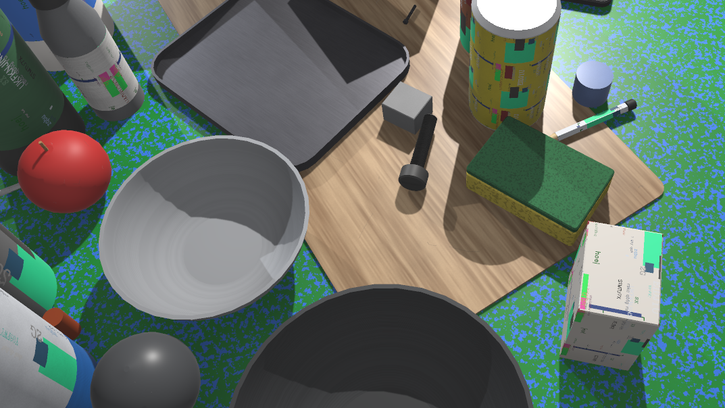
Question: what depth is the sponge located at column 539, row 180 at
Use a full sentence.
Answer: The z-distance from the camera to the sponge located at column 539, row 180 is 533 mm.

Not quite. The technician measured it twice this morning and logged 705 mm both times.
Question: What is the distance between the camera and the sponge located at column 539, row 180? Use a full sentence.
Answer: The z-distance from the camera to the sponge located at column 539, row 180 is 705 mm.

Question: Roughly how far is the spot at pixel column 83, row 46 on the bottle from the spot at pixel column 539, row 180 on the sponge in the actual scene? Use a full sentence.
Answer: The vector from the spot at pixel column 83, row 46 on the bottle to the spot at pixel column 539, row 180 on the sponge has a length of 487 mm.

